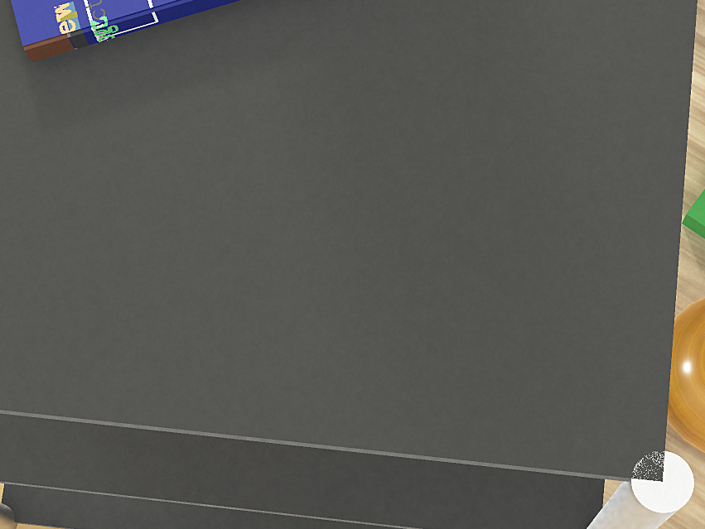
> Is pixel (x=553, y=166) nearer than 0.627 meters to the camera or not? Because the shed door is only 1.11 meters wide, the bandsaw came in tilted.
Yep
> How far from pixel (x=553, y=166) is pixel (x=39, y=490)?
0.456 meters
